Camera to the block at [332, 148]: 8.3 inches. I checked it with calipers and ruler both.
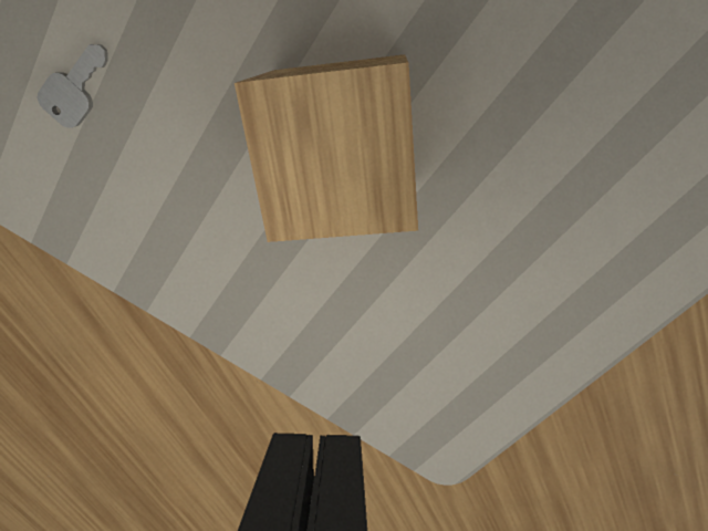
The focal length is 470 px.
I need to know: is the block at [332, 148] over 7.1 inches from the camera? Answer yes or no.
Yes.
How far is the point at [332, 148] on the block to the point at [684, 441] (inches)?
14.1
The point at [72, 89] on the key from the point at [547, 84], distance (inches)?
10.6
